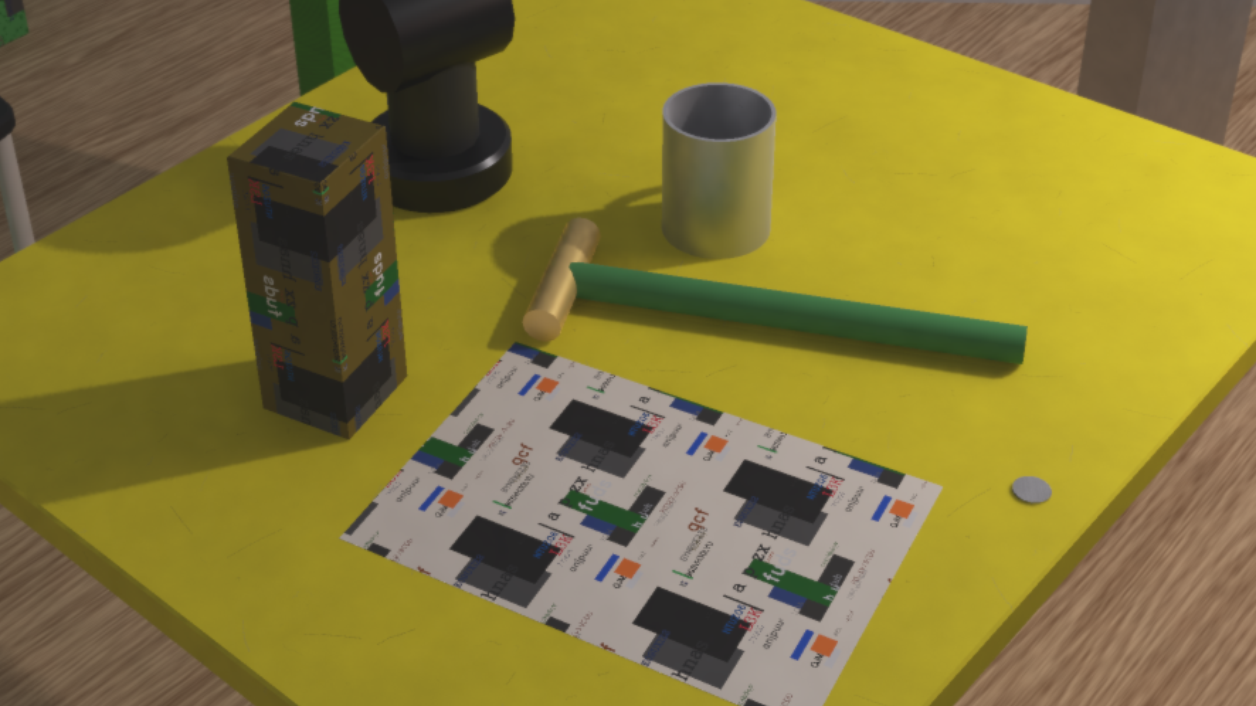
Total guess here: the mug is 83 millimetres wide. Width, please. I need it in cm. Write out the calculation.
Distance ≈ 128.3 cm
Opposite edges: (662, 170), (773, 170)
Size in pixels = 773 - 662 = 111 px
Focal length ≈ 1830 px
Physical size = distance · size in pixels / focal length = 128.3 · 111 / 1830 = 7.8 cm
